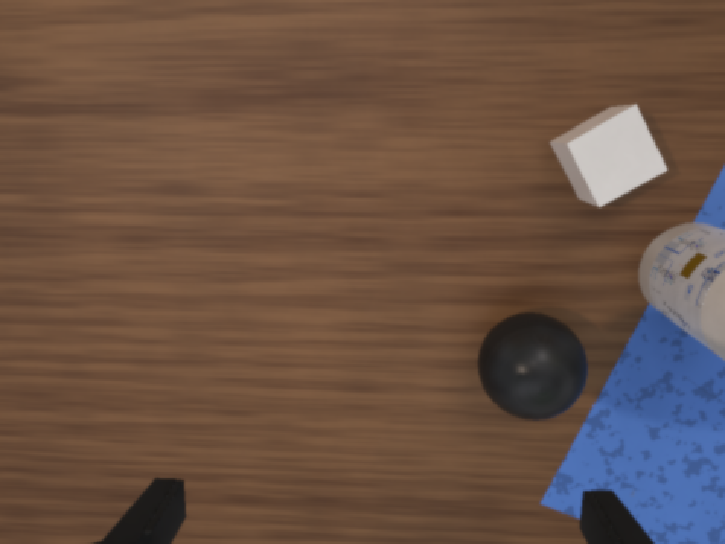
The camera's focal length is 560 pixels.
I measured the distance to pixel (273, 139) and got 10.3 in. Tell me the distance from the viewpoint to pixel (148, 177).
Approximately 10.7 in
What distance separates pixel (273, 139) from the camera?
10.3 in
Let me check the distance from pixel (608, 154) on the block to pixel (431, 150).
Approximately 3 in
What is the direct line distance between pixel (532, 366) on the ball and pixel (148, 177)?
Approximately 7.8 in
